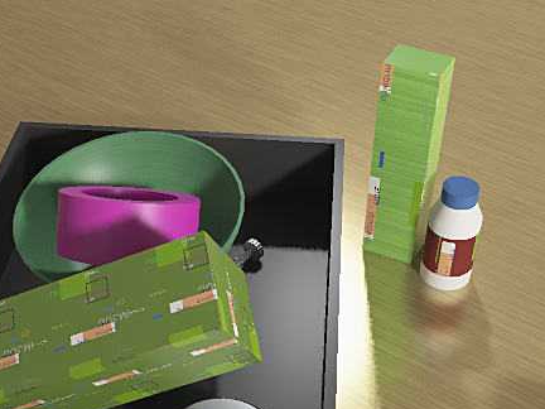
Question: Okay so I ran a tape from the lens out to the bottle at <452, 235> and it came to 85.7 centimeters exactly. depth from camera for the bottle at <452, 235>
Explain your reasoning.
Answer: Distance from the camera ≈ 85.7 cm (as stated)
Answer: 85.7 cm
